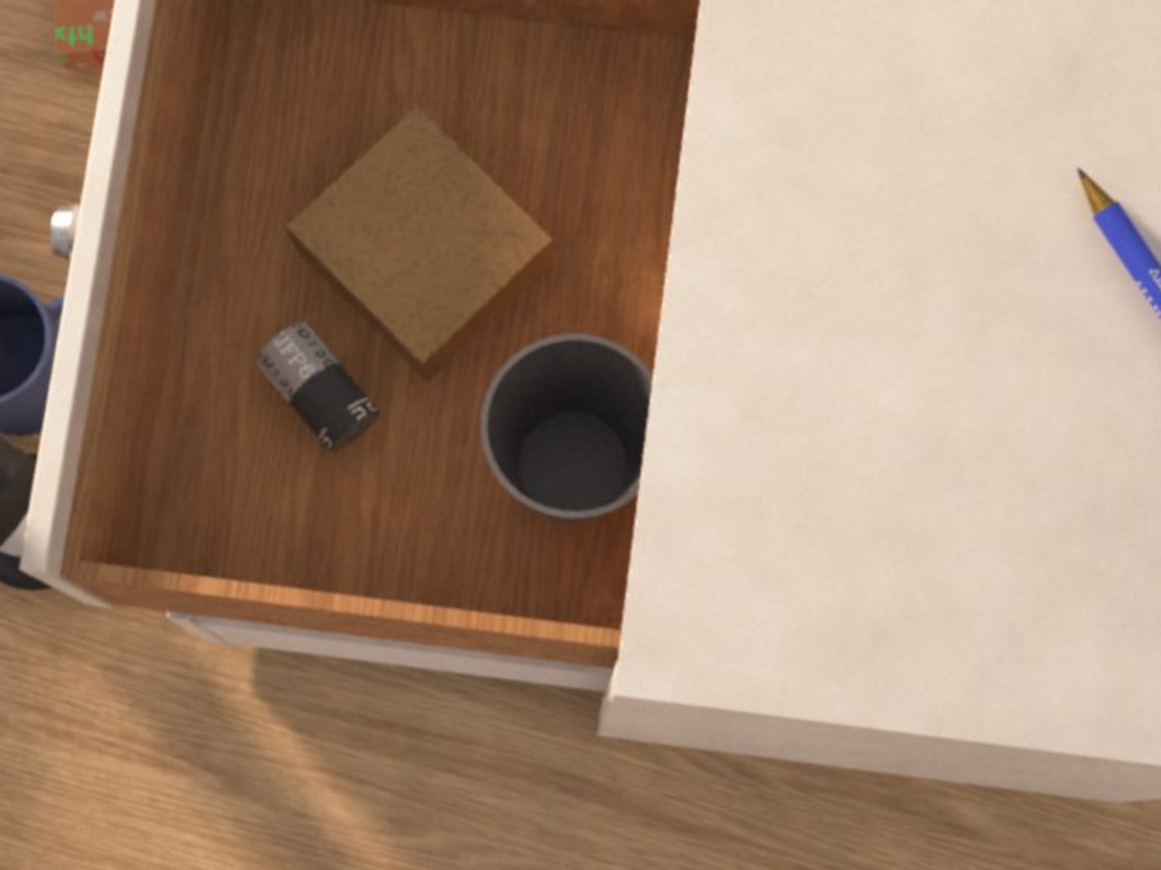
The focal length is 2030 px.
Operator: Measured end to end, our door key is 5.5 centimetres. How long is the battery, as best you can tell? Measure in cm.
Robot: 6.5 centimetres, roughly.
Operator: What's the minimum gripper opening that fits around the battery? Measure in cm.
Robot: 3.2 centimetres wide.
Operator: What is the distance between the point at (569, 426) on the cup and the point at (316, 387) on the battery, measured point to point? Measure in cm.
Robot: Estimated: 13.2 centimetres.
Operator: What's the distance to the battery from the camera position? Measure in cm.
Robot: That's 102.8 centimetres.
